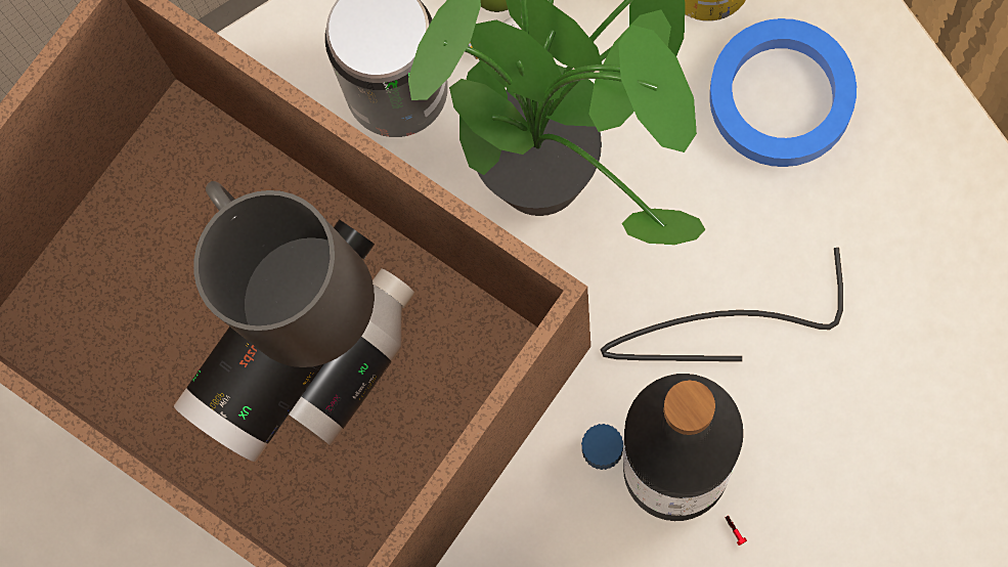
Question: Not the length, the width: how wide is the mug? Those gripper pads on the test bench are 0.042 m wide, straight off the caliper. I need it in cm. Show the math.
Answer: Distance from the camera ≈ 148.3 cm
Edge pixels: (212, 219), (359, 336)
Apparent size = √((359 - 212)² + (336 - 219)²) = 188 px
Focal length ≈ 2290 px
True size = distance from the camera · apparent size / focal length = 148.3 · 188 / 2290 = 12.2 cm
